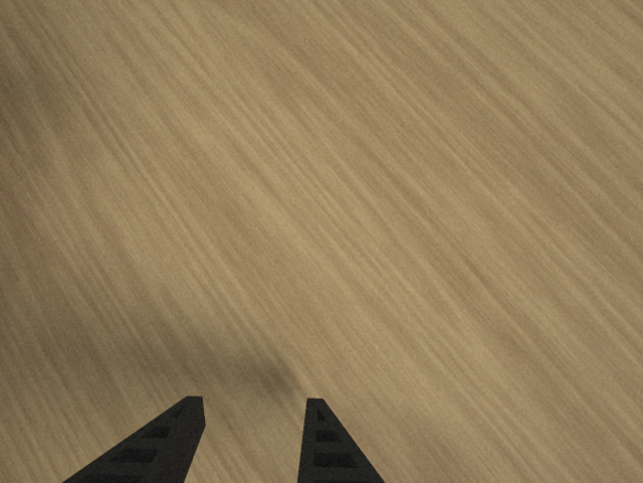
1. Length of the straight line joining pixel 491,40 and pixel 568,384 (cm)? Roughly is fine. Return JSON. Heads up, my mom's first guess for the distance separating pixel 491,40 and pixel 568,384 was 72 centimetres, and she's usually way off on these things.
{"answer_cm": 11}
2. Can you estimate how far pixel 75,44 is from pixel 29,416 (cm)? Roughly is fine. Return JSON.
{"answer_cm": 14}
